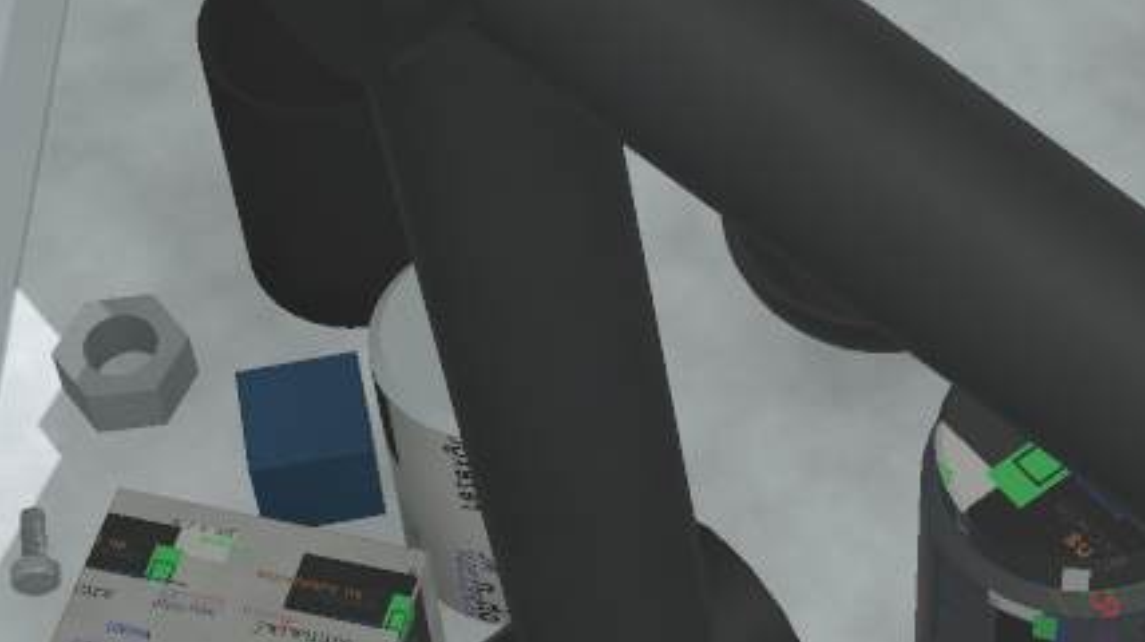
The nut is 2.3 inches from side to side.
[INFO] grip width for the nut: 2.3 inches
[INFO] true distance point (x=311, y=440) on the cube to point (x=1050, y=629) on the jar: 13.7 inches
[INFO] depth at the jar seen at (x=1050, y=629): 46.4 inches
